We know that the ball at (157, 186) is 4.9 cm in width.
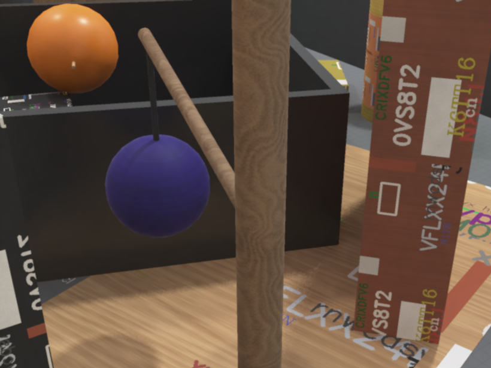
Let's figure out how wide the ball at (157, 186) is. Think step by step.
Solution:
Actual size = 4.9 cm (from the question)
No estimate is needed, so the answer is 4.9 cm.
